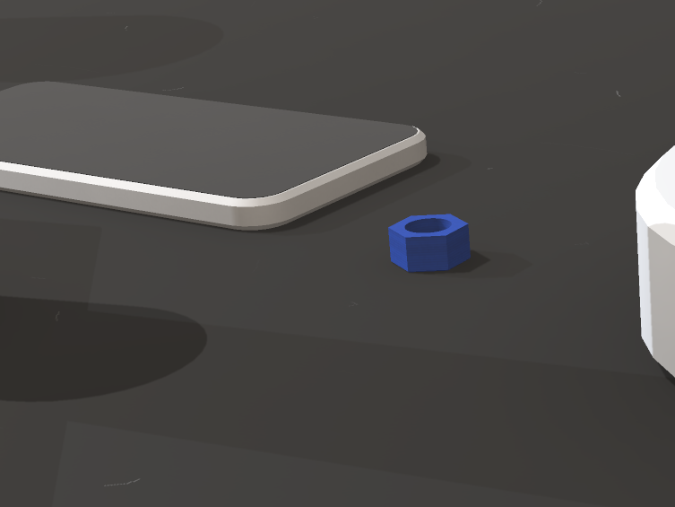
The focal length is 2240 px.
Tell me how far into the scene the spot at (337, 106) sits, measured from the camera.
658 mm from the camera.
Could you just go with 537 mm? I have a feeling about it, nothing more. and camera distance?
About 658 mm.
